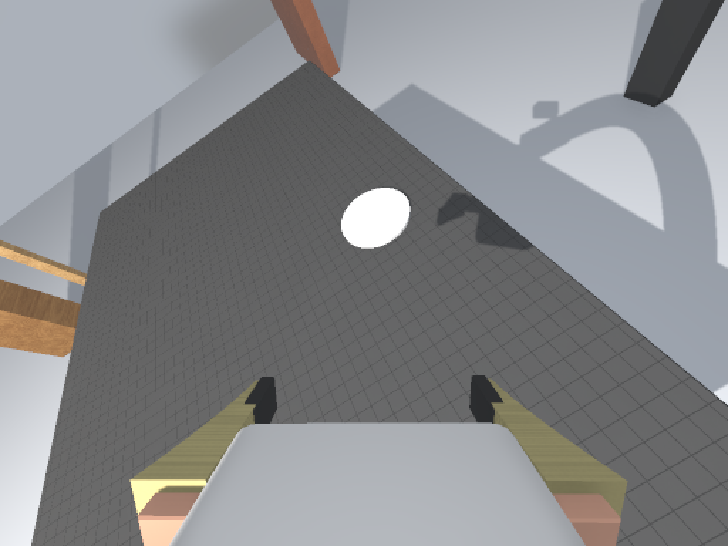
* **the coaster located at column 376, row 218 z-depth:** 14 inches.
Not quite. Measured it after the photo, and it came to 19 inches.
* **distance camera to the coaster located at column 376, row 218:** 19 inches.
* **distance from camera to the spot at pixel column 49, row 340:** 85 inches.
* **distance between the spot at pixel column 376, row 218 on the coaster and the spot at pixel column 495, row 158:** 60 inches.
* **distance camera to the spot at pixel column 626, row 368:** 11 inches.
